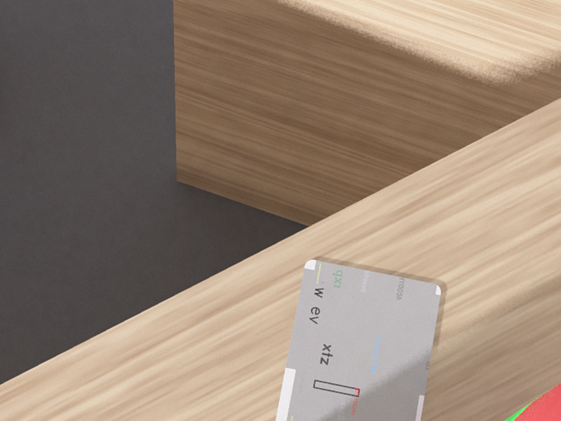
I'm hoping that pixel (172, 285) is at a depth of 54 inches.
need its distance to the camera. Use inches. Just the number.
43

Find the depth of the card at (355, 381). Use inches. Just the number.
22

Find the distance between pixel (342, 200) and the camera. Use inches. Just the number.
40.3

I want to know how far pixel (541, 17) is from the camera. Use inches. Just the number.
26.7

